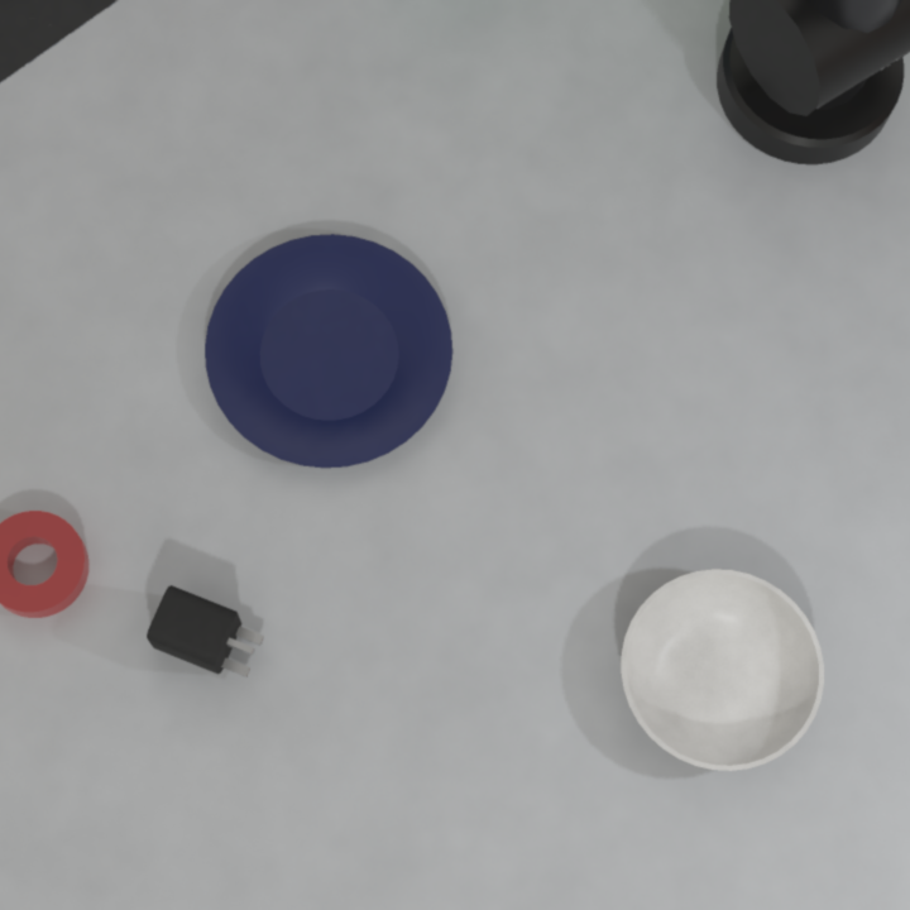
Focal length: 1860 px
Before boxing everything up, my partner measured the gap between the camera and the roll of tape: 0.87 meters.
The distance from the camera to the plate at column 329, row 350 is 0.91 meters.
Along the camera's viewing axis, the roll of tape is 0.87 meters out.
